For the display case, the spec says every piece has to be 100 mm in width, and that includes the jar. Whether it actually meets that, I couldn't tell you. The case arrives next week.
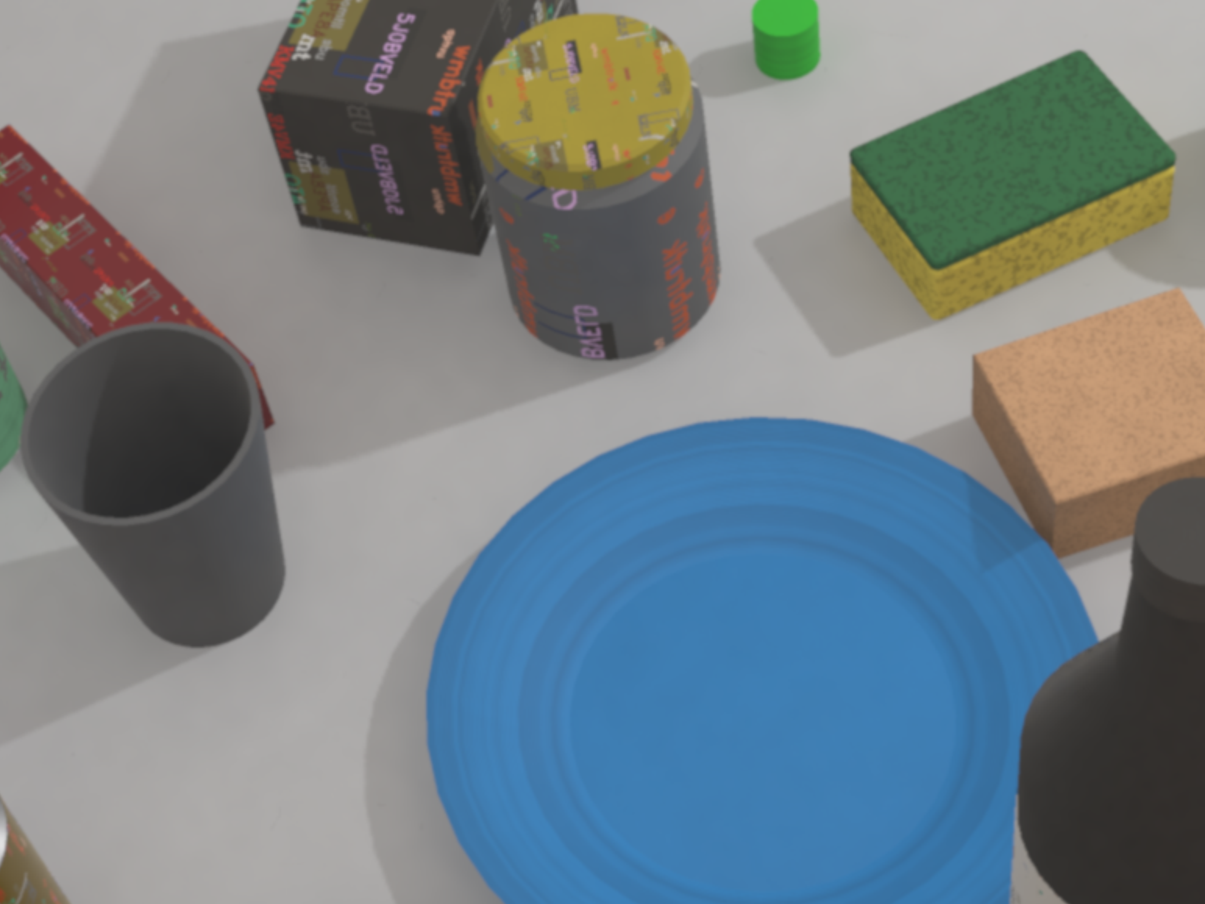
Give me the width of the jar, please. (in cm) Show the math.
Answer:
Distance from the camera ≈ 95.4 cm
Endpoints: (489, 199), (709, 174)
Size in pixels = √((709 − 489)² + (199 − 174)²) = 221 px
Focal length ≈ 2460 px
Physical size = distance from the camera × size in pixels / focal length = 95.4 × 221 / 2460 = 8.6 cm
